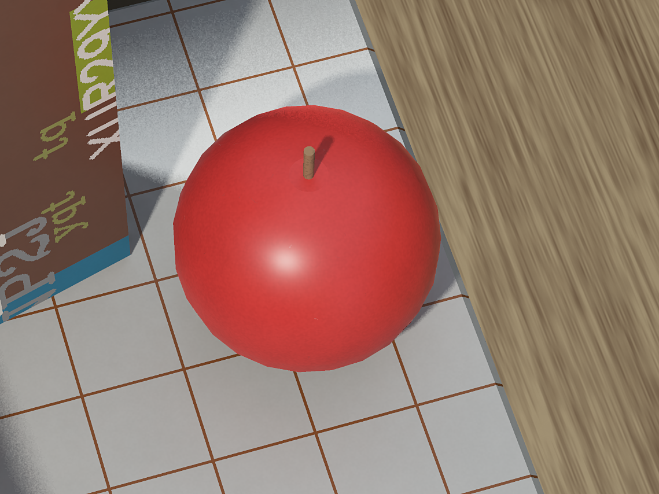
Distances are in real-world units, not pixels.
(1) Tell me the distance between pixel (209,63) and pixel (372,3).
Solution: around 1078 mm
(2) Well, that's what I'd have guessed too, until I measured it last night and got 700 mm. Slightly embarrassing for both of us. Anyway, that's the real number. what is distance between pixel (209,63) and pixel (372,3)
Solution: 700 mm
